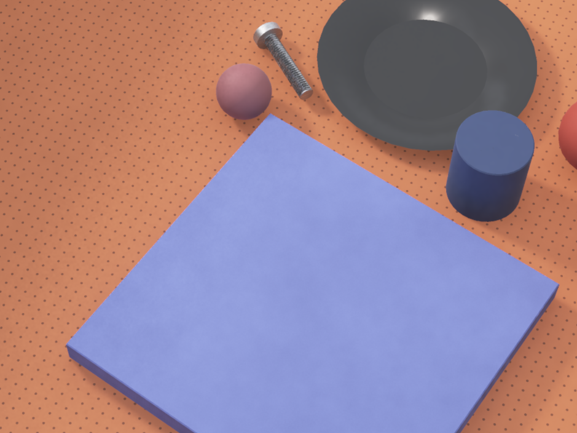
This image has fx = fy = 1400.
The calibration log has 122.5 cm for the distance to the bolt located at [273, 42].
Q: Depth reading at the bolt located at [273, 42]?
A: 122.5 cm
